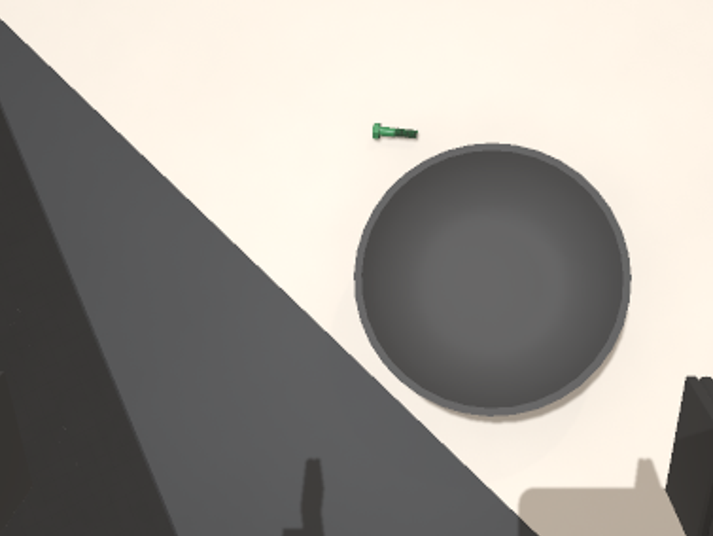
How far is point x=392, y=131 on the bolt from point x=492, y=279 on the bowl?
0.08 m
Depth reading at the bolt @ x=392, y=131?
0.32 m
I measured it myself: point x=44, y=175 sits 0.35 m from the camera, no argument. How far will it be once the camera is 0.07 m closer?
0.28 m
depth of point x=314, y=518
0.31 m
